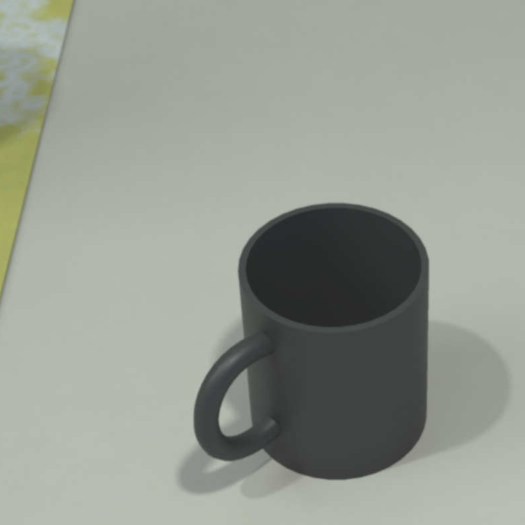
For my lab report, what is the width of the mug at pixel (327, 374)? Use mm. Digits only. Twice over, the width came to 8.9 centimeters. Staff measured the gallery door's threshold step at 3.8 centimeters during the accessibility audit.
89
